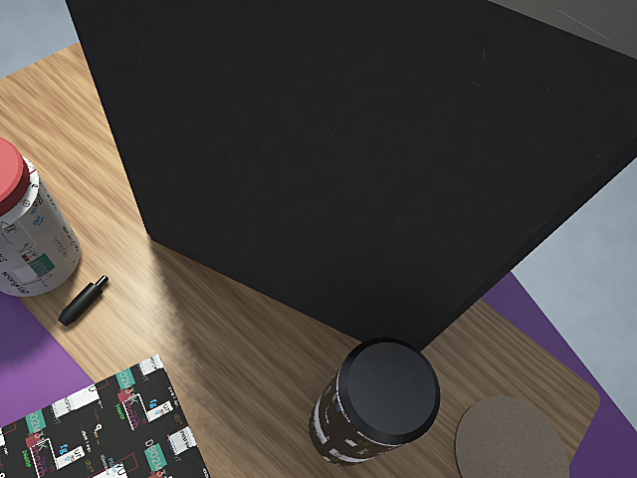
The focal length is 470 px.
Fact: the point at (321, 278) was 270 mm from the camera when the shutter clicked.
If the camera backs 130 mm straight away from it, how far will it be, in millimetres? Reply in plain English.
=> It works out to 400 mm.
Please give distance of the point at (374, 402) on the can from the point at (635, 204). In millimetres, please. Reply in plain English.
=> The 3D distance between the point at (374, 402) on the can and the point at (635, 204) comes to 1425 mm.
